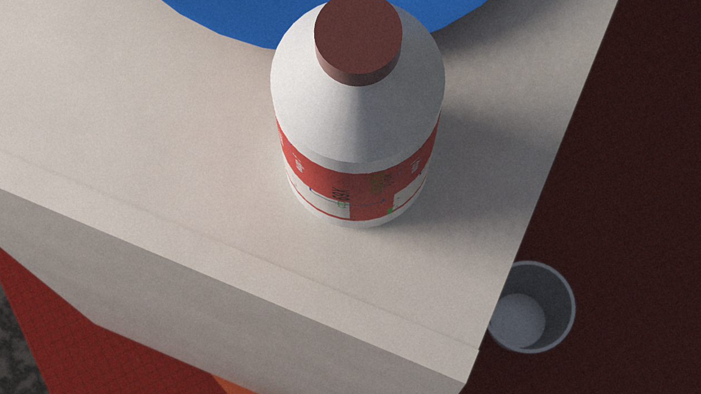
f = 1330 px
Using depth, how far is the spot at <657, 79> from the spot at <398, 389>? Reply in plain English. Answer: The Euclidean distance from the spot at <657, 79> to the spot at <398, 389> measures 62.5 centimeters.
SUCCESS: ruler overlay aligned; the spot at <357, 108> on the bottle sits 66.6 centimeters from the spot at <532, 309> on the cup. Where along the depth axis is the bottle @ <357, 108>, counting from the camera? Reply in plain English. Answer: The bottle @ <357, 108> sits 42.8 centimeters from the camera.
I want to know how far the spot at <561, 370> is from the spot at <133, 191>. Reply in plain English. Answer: The 3D distance between the spot at <561, 370> and the spot at <133, 191> comes to 59.2 centimeters.
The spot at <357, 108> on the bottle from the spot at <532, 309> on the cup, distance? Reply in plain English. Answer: The Euclidean distance from the spot at <357, 108> on the bottle to the spot at <532, 309> on the cup measures 66.6 centimeters.
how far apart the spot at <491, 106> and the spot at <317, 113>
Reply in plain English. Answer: The Euclidean distance from the spot at <491, 106> to the spot at <317, 113> measures 13.7 centimeters.
